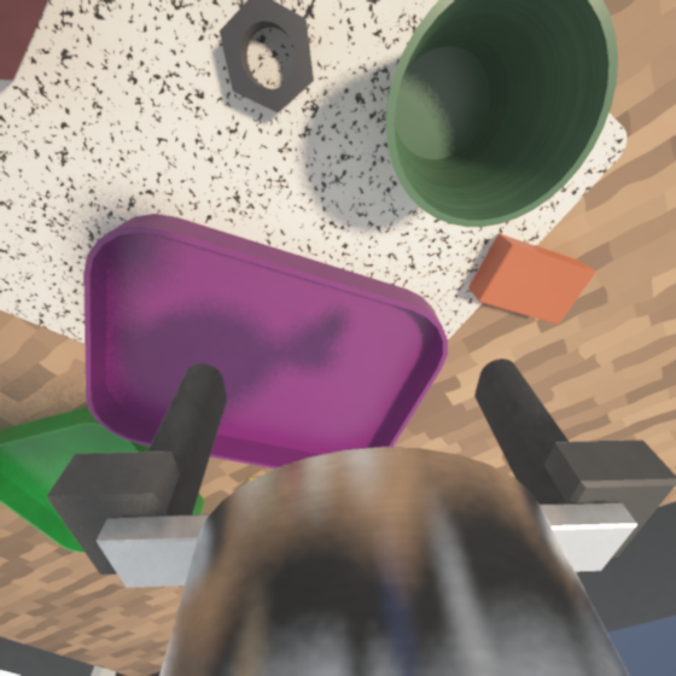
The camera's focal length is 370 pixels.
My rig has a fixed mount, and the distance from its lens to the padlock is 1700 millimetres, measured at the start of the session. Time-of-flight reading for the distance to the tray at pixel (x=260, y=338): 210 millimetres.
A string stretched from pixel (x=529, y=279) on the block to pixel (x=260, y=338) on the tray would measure 142 millimetres.
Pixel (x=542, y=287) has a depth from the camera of 183 millimetres.
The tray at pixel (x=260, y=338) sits 210 millimetres from the camera.
